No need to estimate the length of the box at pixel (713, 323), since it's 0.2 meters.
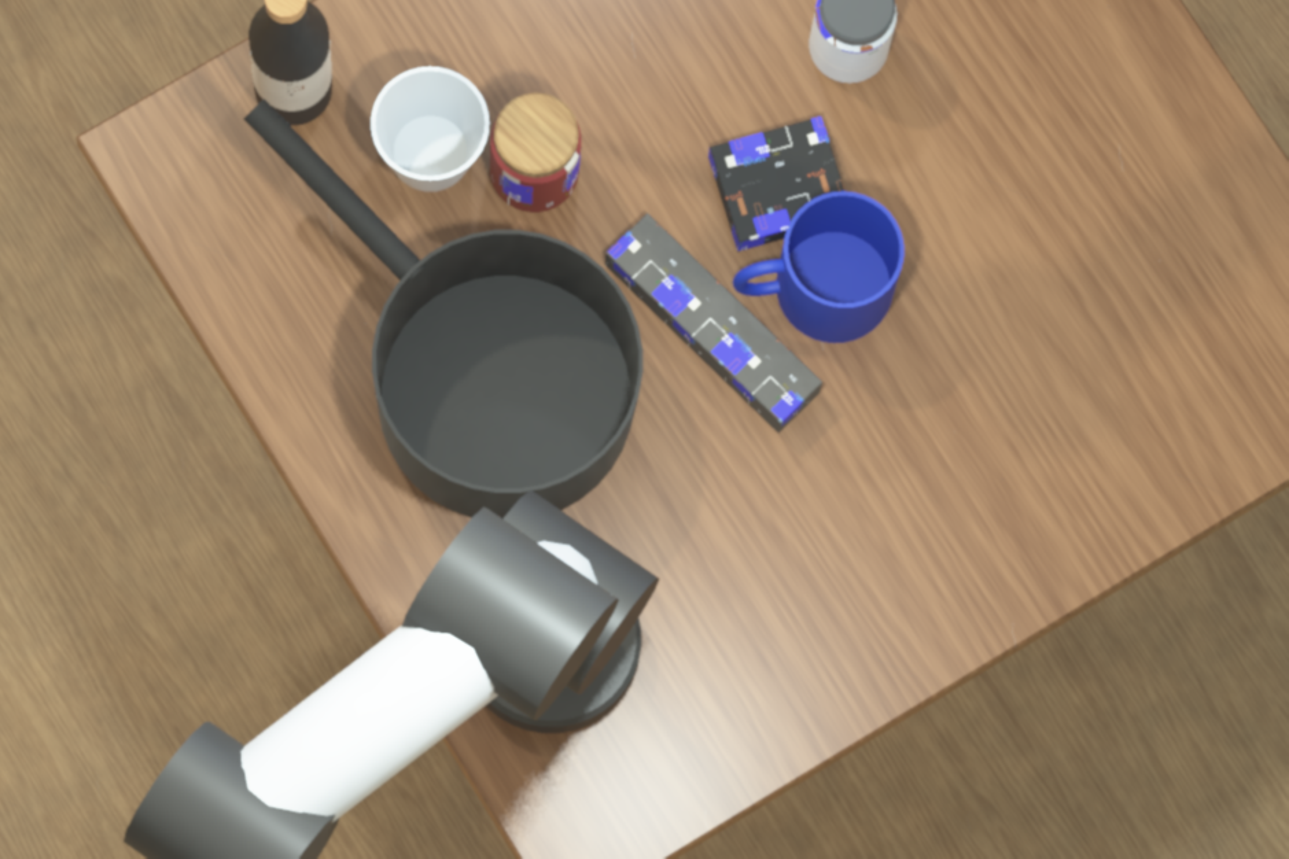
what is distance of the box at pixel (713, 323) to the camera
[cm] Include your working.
Real size ≈ 20.0 cm, as given
Edges: (623, 236), (802, 409)
Size in pixels = √((802 − 623)² + (409 − 236)²) = 249 px
Focal length ≈ 5860 px
Distance from the camera = focal length × real size ÷ size in pixels = 5860 × 20.0 ÷ 249 = 470.7 cm
